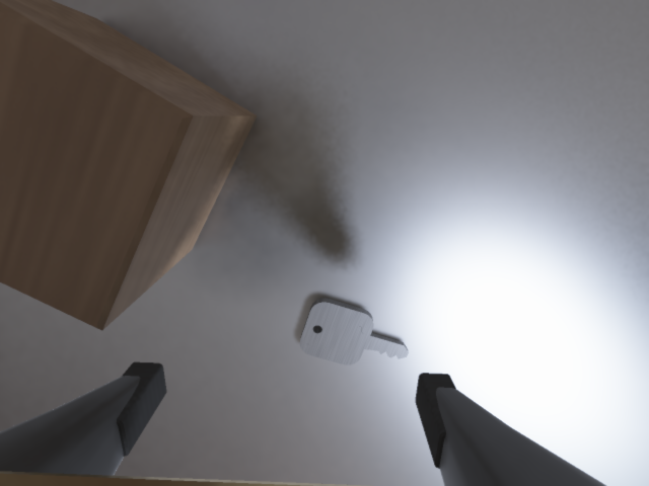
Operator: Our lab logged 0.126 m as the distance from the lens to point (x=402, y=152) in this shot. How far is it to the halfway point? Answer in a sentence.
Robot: It works out to 0.063 m.
